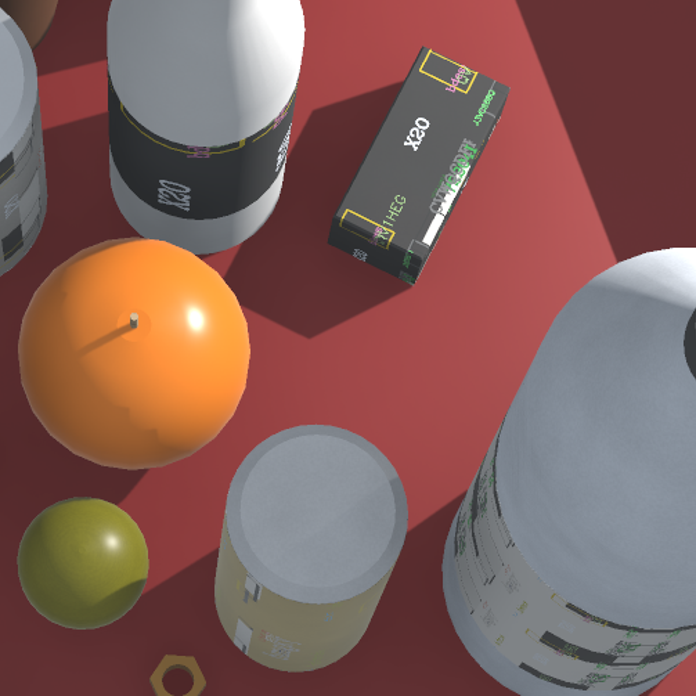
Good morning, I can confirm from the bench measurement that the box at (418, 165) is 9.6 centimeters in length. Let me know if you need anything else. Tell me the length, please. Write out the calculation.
Physical size ~ 9.6 cm (your figure)
Answer: 9.6 cm
